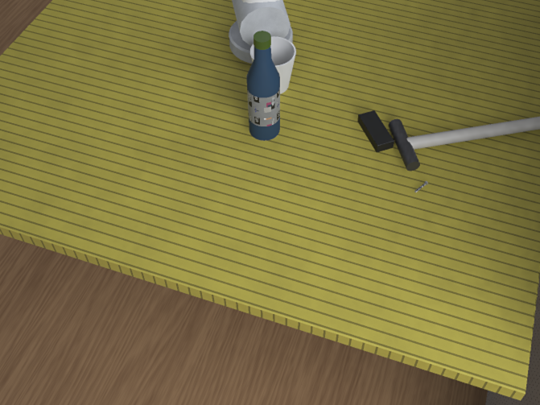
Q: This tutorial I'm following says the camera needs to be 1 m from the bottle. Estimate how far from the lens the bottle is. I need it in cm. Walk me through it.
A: Physical size ≈ 5.7 cm
Edge pixels: (247, 85), (279, 85)
Size in the image = 279 - 247 = 32 px
Focal length ≈ 680 px
Distance from the camera = focal length * physical size / size in the image = 680 * 5.7 / 32 = 121.1 cm
